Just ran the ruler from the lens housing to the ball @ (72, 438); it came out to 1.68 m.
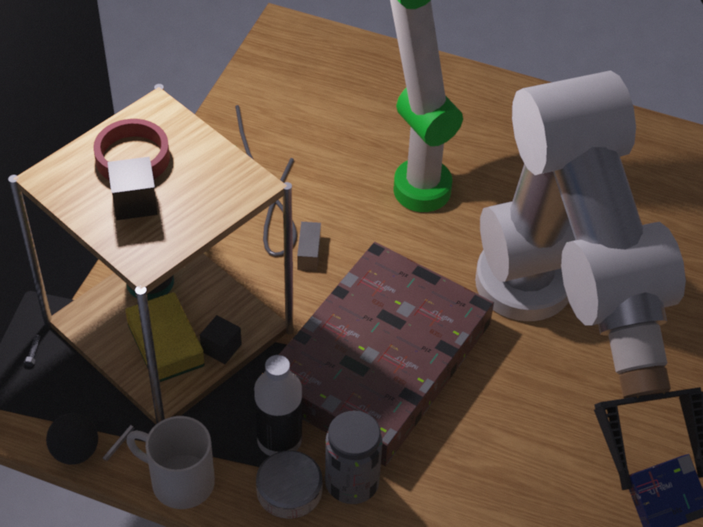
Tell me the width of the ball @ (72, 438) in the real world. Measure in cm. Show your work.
Depth ≈ 168.0 cm (from the question)
Endpoints: (46, 438), (97, 438)
Size in the image = 97 - 46 = 51 px
Focal length ≈ 1390 px
Physical size = depth * size in the image / focal length = 168.0 * 51 / 1390 = 6.2 cm
